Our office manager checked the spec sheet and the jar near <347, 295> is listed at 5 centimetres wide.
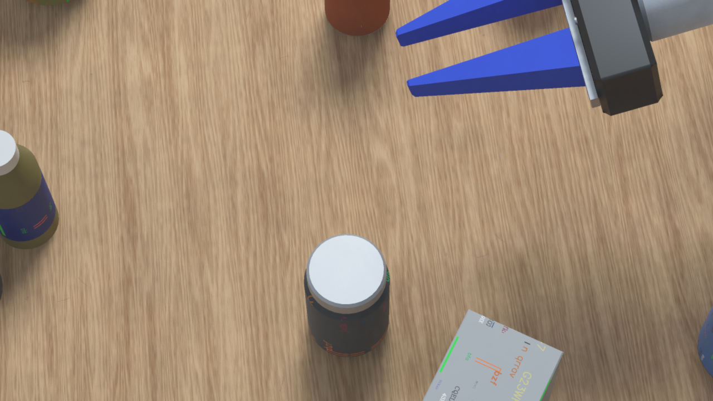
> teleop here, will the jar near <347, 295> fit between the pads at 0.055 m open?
Yes
